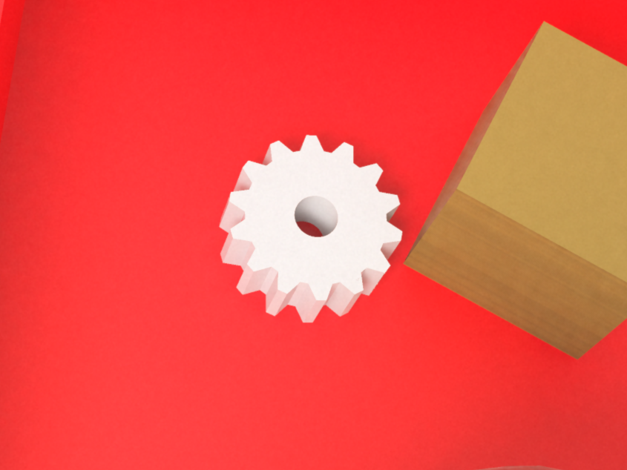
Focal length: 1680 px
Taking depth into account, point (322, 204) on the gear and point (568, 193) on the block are 2.2 in apart.
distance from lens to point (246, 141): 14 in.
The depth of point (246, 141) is 14 in.
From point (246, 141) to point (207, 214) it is 0.8 in.
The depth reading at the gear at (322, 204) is 13.5 in.
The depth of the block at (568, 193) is 12.5 in.
